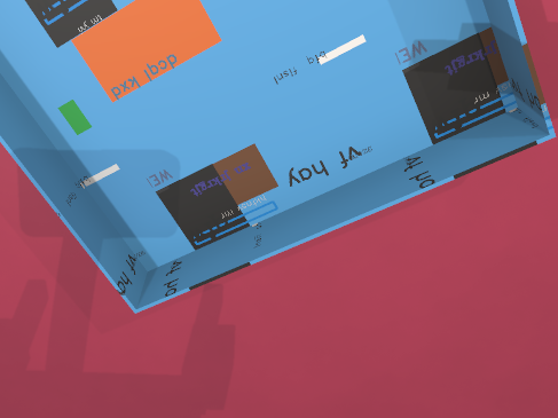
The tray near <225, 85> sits 36 cm from the camera.
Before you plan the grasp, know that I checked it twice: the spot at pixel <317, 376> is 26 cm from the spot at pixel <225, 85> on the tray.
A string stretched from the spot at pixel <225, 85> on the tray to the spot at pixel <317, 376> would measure 26 cm.
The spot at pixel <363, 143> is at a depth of 38 cm.
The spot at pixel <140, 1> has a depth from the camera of 33 cm.
